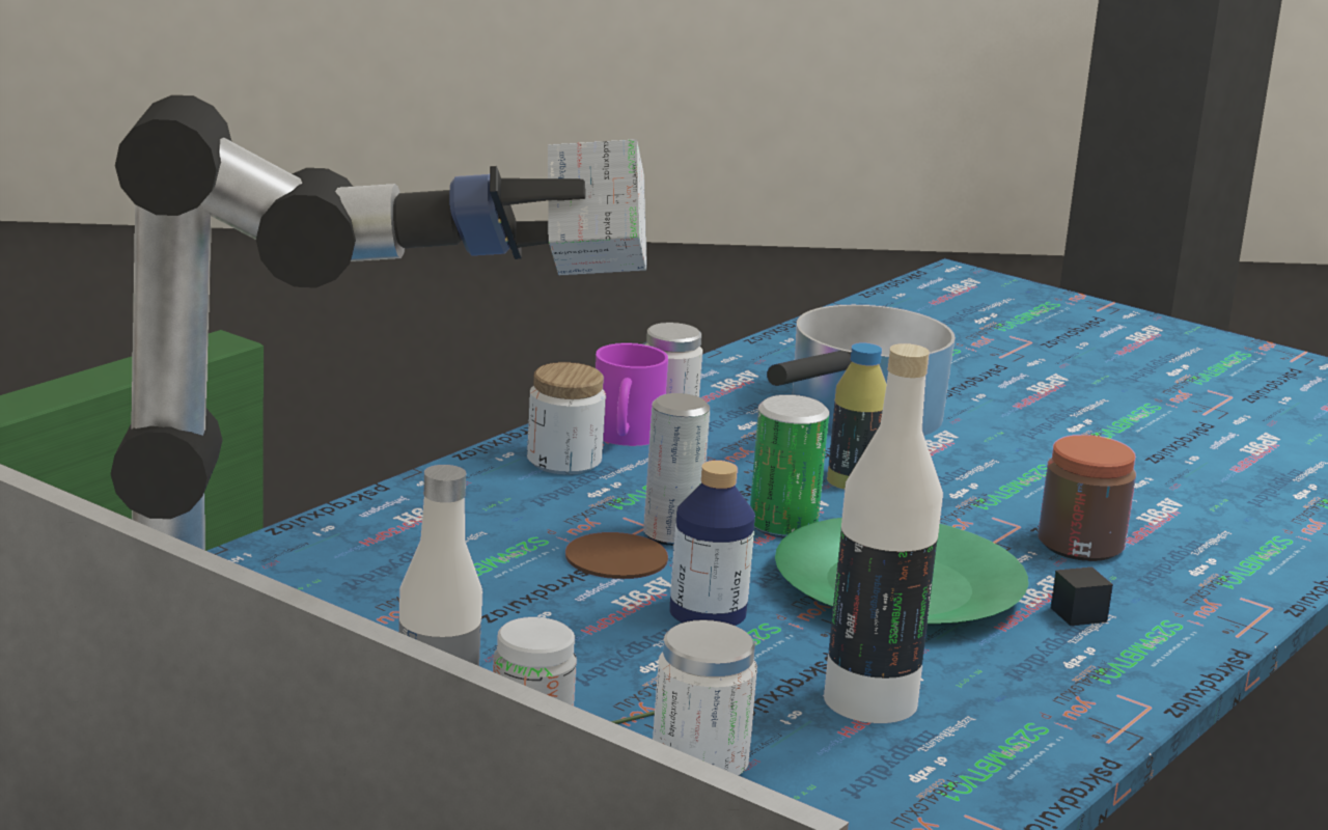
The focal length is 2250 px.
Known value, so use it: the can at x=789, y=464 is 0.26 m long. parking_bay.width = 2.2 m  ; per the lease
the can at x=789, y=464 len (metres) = 0.26
